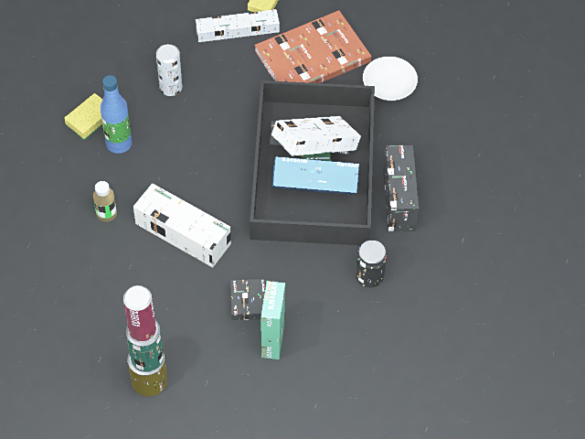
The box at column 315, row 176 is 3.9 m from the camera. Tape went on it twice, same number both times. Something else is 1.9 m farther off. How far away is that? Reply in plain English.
That comes to 5.8 m.

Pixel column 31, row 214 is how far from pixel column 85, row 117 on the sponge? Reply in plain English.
The segment joining pixel column 85, row 117 on the sponge and pixel column 31, row 214 has a length of 0.33 m.

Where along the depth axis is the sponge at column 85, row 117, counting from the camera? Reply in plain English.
The sponge at column 85, row 117 has a depth from the camera of 4.1 m.

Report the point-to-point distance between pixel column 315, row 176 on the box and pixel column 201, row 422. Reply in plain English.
Straight-line distance, pixel column 315, row 176 on the box to pixel column 201, row 422: 0.73 m.

